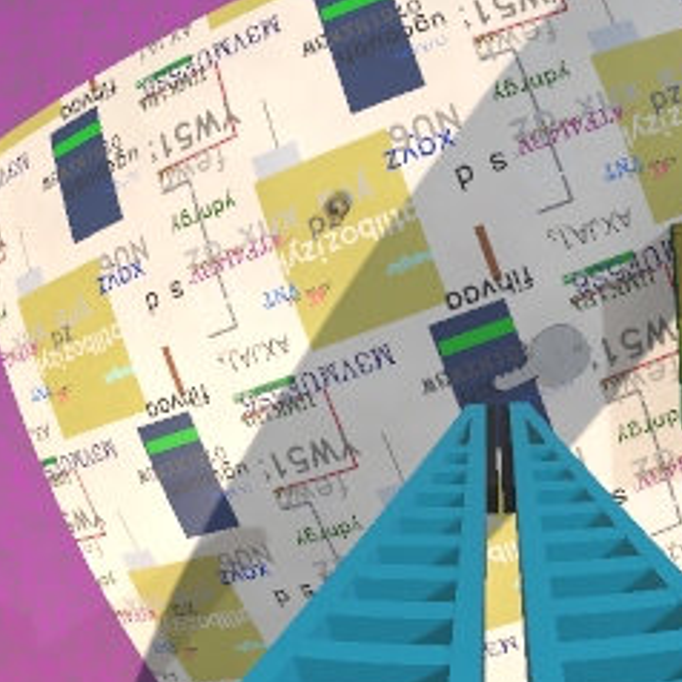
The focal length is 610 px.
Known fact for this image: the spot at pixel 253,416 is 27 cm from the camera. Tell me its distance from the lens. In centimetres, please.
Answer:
27 cm
